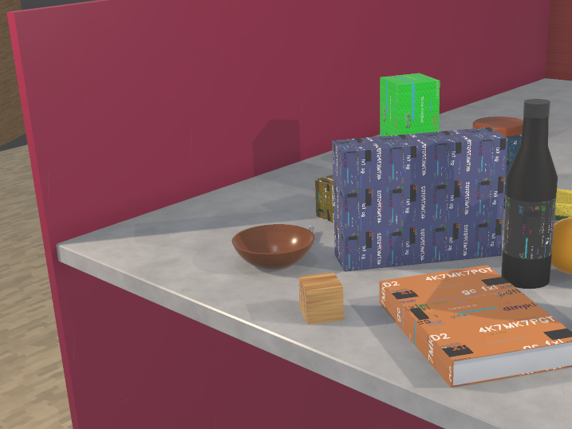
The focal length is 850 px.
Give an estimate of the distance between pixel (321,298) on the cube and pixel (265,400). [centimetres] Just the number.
80.2

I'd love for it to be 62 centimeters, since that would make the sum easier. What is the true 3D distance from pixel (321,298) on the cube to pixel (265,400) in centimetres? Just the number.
80.2

